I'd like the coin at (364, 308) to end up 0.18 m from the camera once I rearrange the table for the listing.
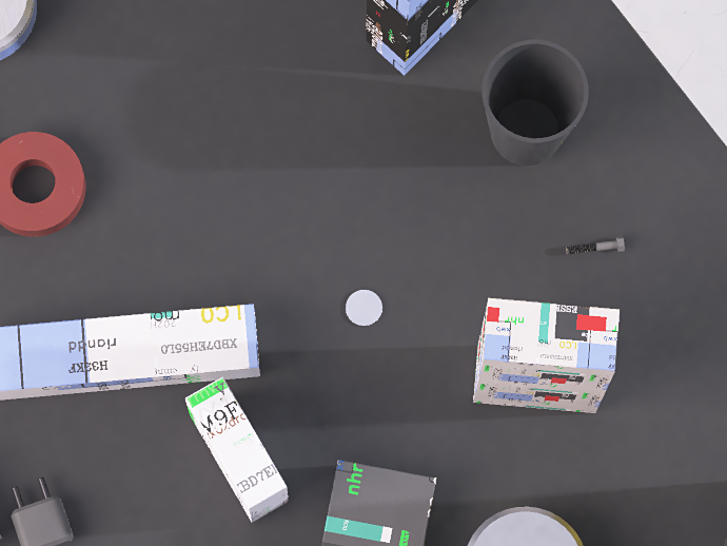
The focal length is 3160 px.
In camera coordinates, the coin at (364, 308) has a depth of 2.21 m.
